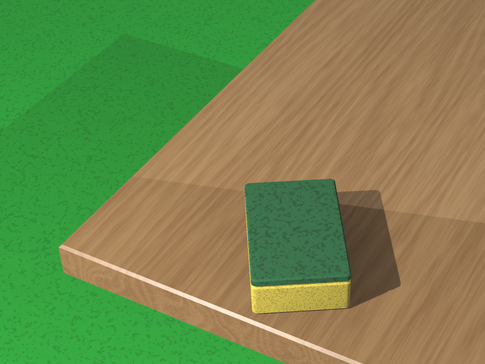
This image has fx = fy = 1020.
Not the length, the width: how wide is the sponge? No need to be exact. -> 0.06 m
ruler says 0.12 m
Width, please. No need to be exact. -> 0.12 m
